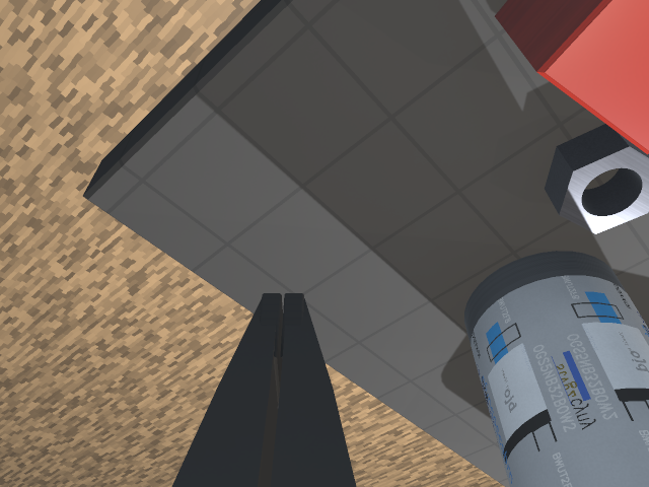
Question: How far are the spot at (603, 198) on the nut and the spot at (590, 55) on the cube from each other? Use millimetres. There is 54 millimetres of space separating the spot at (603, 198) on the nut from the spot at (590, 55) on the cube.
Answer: 54 mm.

